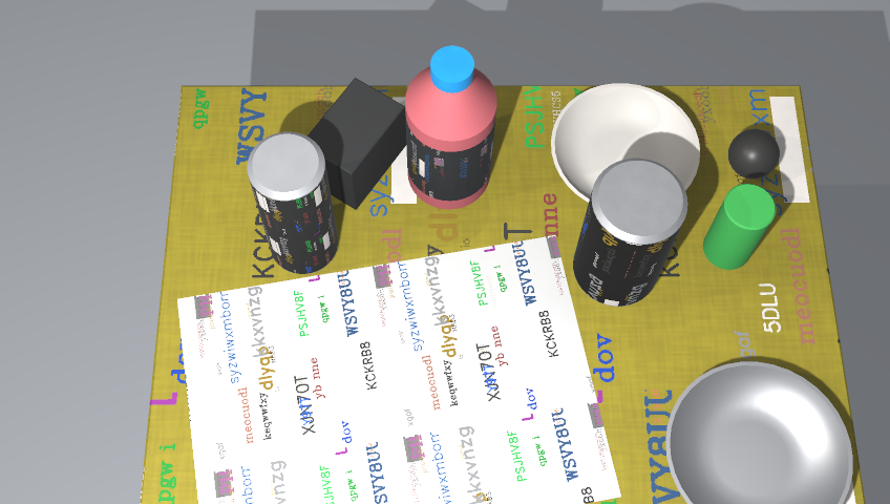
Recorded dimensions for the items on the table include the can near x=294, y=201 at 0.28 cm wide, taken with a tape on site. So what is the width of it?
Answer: It looks closer to 5.1 cm, so I'd double-check that 0.28 cm.
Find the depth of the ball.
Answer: around 91 cm
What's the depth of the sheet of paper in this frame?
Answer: around 86.7 cm
